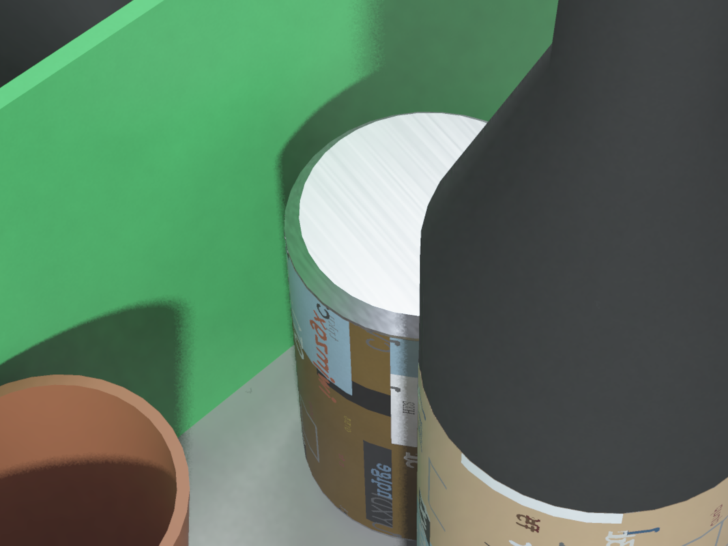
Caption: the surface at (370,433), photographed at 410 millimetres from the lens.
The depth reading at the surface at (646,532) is 311 millimetres.
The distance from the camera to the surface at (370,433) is 410 millimetres.
